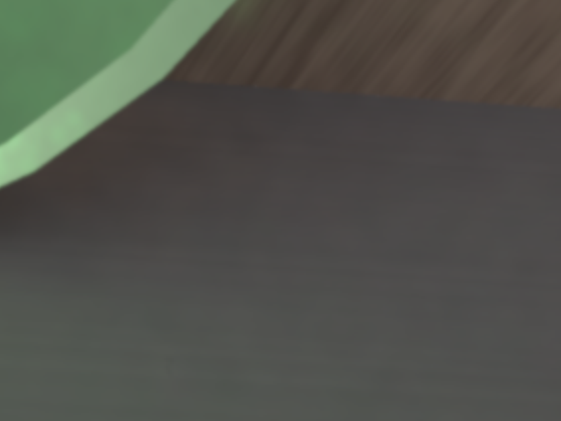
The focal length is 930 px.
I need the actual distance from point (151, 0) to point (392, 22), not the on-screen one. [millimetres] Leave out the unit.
38
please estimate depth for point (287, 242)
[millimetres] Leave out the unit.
82
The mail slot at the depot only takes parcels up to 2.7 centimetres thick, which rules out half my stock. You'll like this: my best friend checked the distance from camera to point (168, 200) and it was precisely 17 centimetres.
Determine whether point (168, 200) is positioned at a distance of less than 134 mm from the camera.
no
